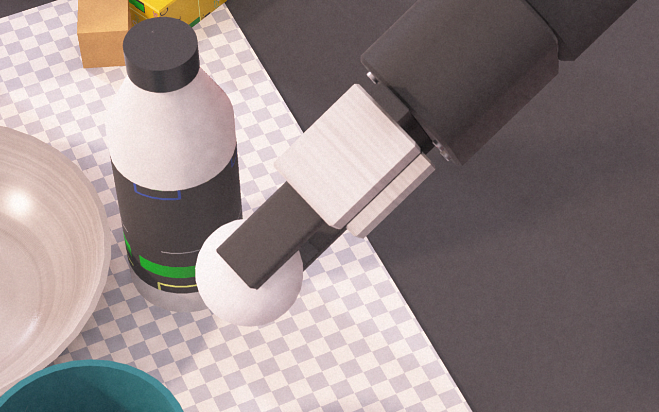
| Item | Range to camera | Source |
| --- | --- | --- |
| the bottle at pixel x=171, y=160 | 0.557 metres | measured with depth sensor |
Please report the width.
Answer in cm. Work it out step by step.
Depth = 55.7 cm (as stated)
Opposite edges: (113, 174), (237, 154)
Size in the image = √((237 − 113)² + (174 − 154)²) = 126 px
Focal length ≈ 1650 px
True size = depth × size in the image ÷ focal length = 55.7 × 126 ÷ 1650 = 4.3 cm
